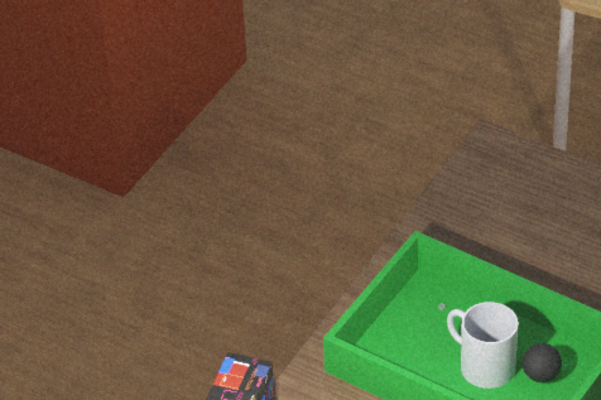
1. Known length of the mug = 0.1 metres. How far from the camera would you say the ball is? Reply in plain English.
Depth: 2.88 metres.
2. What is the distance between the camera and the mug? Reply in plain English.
2.85 metres.
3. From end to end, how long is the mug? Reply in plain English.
0.1 metres.
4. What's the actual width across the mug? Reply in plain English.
0.07 metres
